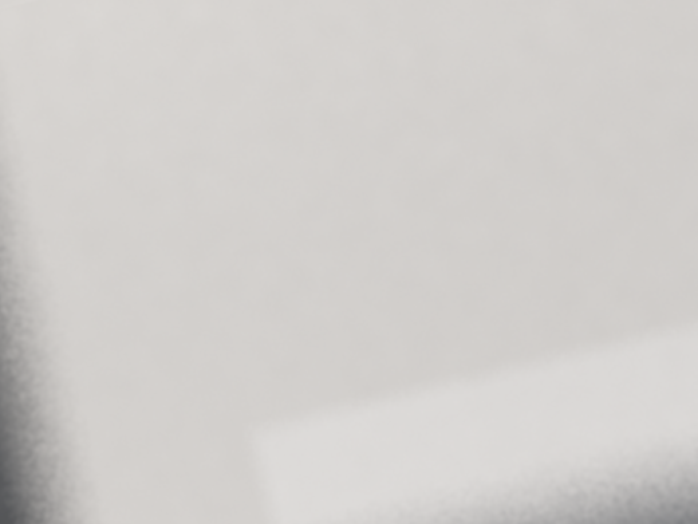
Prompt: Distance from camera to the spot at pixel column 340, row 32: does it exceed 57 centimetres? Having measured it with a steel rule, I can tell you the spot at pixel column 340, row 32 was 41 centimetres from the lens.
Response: no

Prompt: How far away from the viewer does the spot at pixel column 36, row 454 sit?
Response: That's 41 centimetres.

